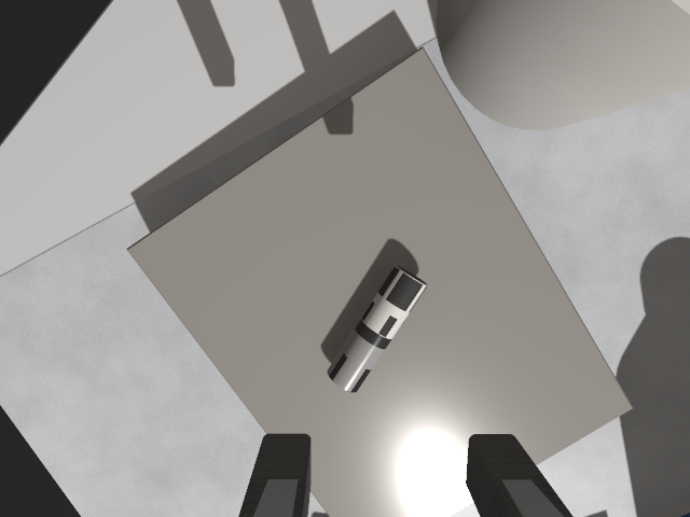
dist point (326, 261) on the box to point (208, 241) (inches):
1.8
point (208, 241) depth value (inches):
6.2
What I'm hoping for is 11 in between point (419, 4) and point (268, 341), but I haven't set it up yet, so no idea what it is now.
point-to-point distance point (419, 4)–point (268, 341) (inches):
6
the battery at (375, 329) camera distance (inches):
5.9
